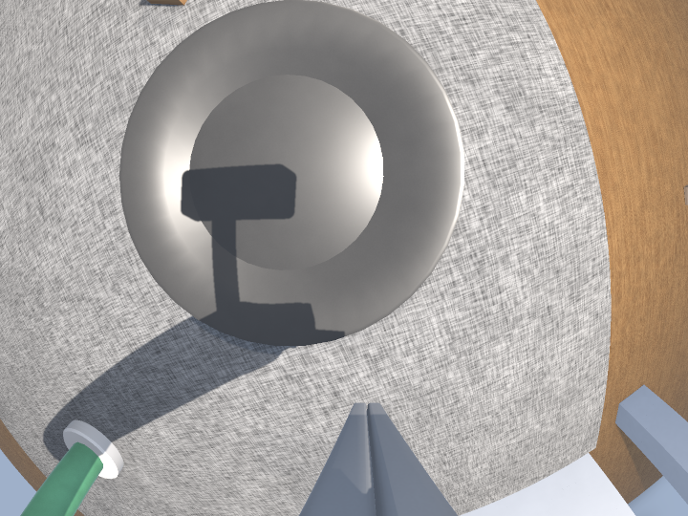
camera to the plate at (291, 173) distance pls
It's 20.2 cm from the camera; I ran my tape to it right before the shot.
20.2 cm
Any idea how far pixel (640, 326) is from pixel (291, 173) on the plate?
Approx. 210.5 cm
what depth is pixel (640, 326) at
Approx. 127.4 cm
